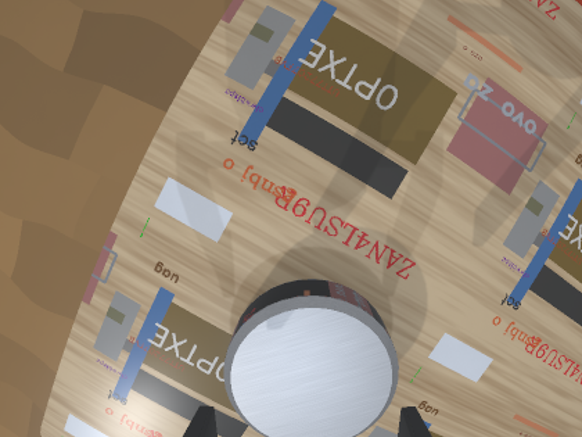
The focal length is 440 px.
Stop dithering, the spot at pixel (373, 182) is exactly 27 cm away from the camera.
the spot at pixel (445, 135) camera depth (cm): 26
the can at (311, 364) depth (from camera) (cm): 24
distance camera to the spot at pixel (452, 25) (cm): 25
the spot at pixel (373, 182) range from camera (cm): 27
